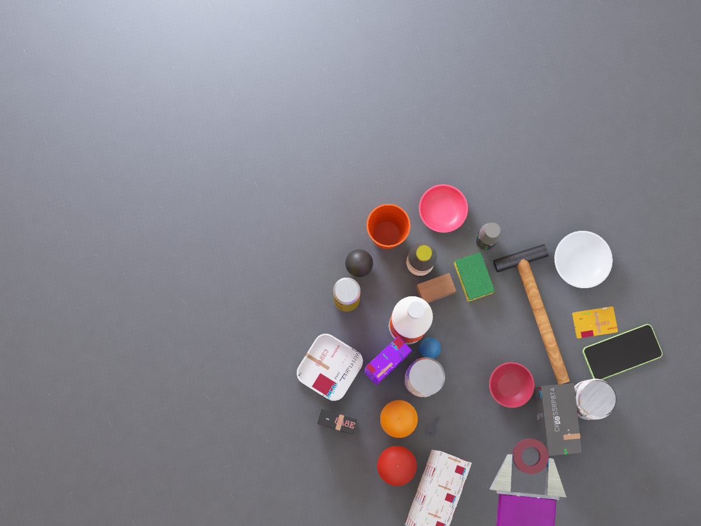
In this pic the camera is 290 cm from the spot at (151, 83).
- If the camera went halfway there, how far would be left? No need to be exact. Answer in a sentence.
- That comes to 145 cm.
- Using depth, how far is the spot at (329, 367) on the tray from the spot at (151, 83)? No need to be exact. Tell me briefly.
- Straight line: 86 cm.
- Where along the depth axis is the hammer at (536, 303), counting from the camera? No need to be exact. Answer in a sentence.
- It's 279 cm away.
